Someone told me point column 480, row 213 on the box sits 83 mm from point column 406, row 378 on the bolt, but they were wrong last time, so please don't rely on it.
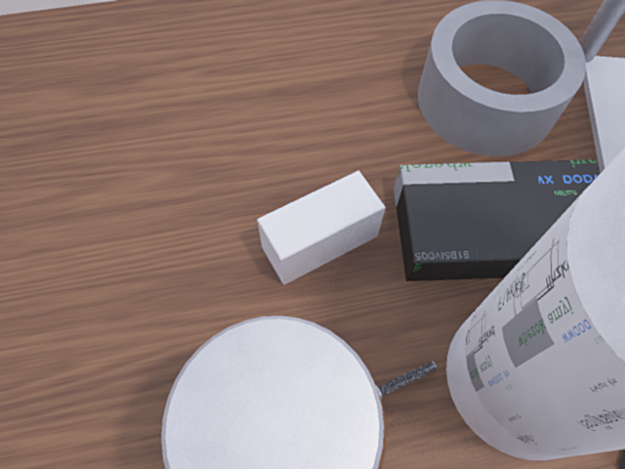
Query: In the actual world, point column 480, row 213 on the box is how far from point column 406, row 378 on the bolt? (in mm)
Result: About 108 mm
